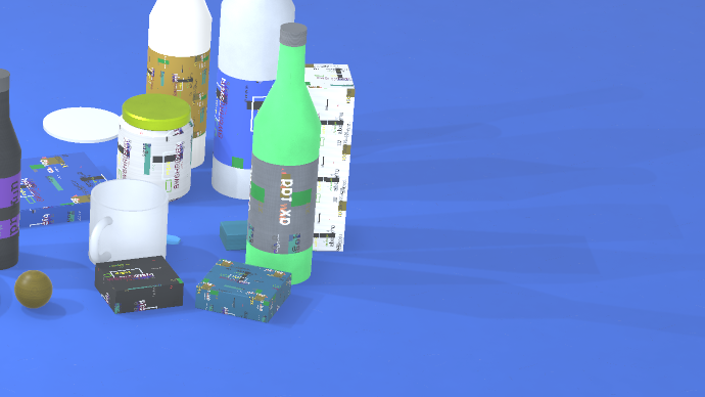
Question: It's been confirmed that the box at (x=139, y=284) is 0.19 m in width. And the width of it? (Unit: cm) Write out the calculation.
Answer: True size ≈ 19.0 cm, as given
So the width is 19.0 cm.
